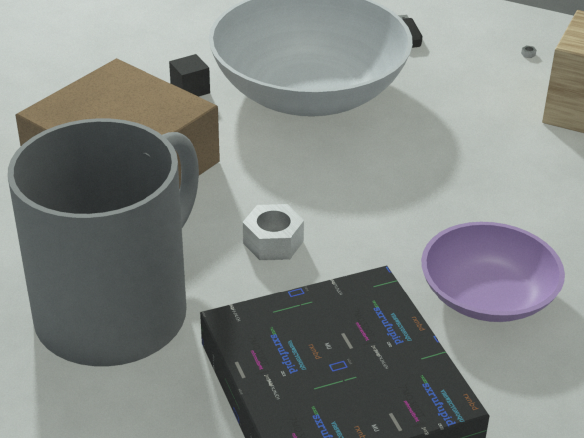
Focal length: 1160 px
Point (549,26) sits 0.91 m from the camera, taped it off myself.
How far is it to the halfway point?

Going by the figure you gave, it's 0.455 m.

